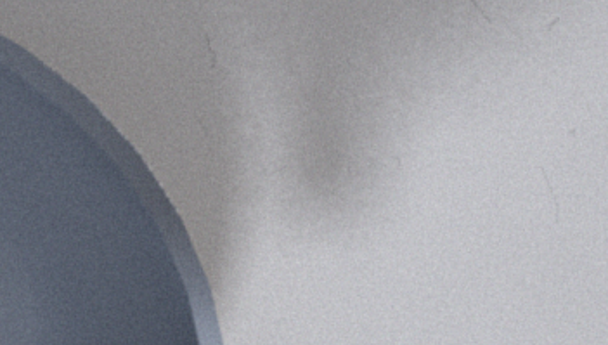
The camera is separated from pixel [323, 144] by 14.2 cm.
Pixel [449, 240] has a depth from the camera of 14.6 cm.
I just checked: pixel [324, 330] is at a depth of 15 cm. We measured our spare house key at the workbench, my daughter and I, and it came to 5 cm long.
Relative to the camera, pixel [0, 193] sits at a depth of 14 cm.
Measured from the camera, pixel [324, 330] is 15 cm away.
